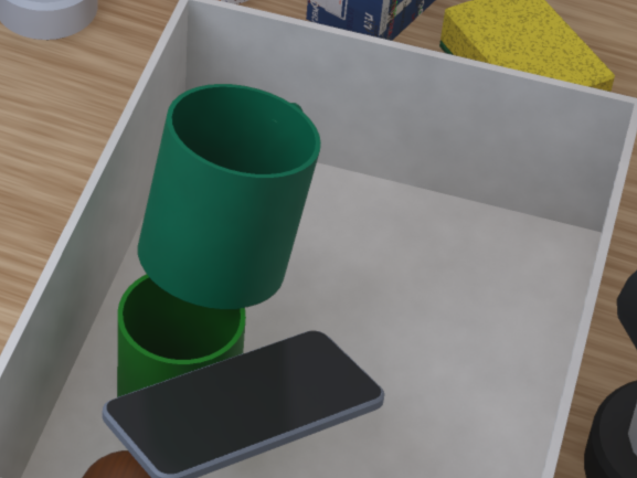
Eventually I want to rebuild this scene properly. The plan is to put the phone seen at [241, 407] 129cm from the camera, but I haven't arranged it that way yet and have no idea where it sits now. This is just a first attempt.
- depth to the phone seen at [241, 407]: 111cm
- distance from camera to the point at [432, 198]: 136cm
